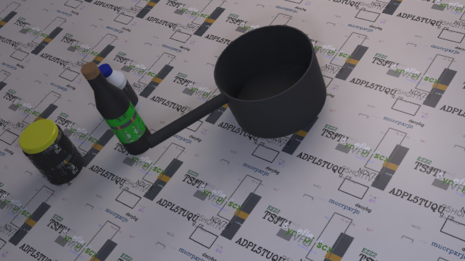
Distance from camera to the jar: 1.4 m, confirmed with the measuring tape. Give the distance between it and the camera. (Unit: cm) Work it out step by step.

Depth ≈ 140.0 cm (your figure)
No estimate is needed, so the answer is 140.0 cm.
